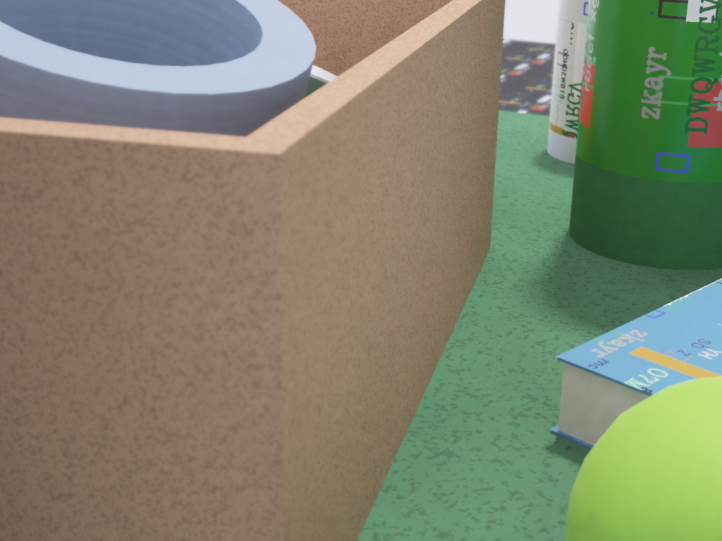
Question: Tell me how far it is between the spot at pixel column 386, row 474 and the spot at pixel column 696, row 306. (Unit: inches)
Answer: about 5 in

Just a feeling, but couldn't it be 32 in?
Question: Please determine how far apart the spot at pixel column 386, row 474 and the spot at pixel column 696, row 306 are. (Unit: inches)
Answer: about 5 in

